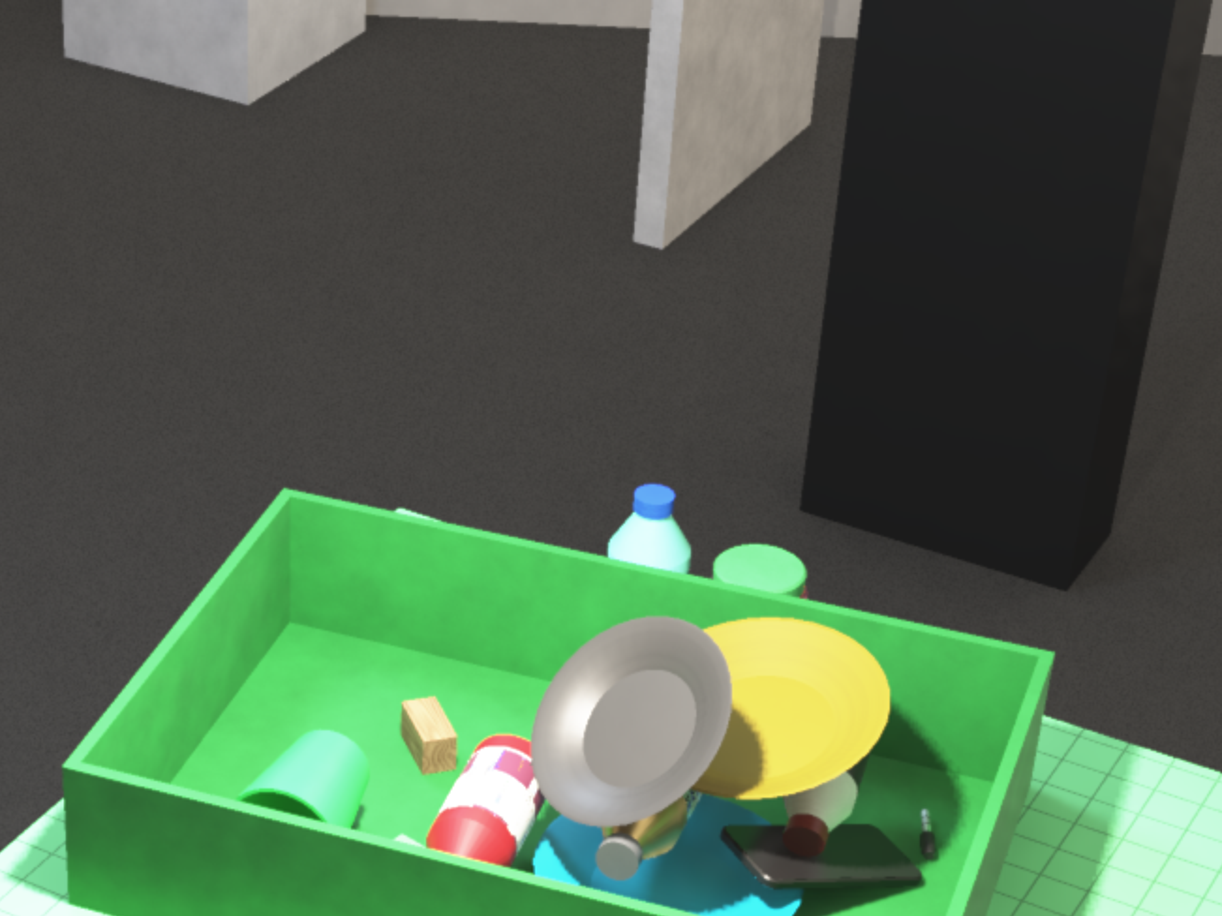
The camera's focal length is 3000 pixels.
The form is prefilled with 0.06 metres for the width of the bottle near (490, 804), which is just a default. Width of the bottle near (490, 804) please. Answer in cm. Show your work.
Depth ~ 207.1 cm
Opposite edges: (456, 783), (533, 823)
Size in the image = sqrt((533 - 456)**2 + (823 - 783)**2) = 87 px
Actual size = depth * size in the image / focal length = 207.1 * 87 / 3000 = 6.0 cm
